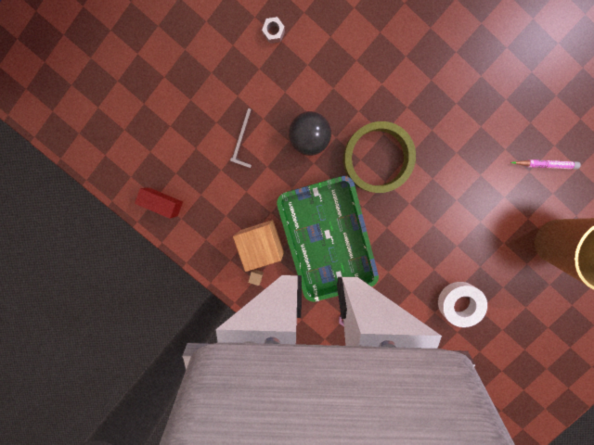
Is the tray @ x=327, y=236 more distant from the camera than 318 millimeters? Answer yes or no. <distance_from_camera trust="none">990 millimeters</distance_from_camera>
Yes

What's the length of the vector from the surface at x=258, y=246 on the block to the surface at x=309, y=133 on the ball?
Roughly 158 millimeters

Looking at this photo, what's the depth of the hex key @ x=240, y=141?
Roughly 452 millimeters

